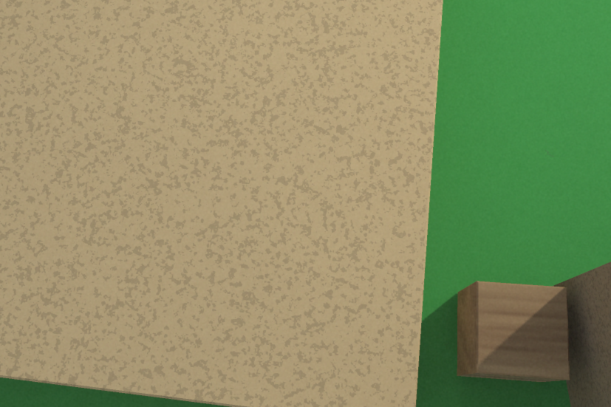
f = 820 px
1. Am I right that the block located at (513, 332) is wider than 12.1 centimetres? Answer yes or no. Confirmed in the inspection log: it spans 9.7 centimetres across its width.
no
